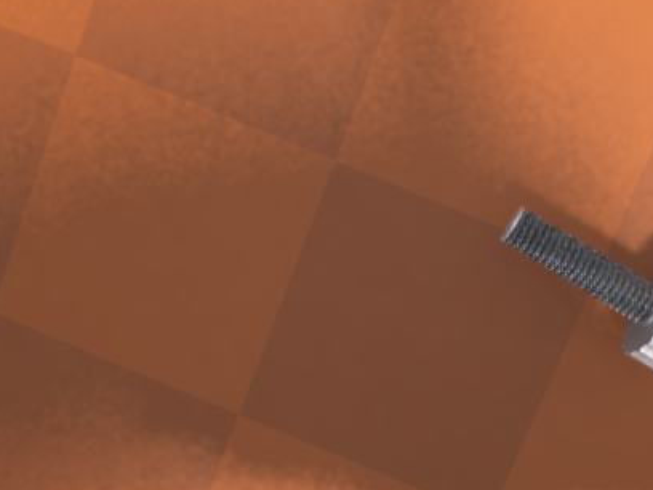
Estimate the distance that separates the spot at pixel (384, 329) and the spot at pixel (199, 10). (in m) 0.073 m
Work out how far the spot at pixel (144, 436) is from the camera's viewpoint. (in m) 0.15 m
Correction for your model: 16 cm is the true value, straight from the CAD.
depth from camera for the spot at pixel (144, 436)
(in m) 0.16 m
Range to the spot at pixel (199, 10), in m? 0.149 m
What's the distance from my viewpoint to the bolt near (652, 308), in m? 0.123 m
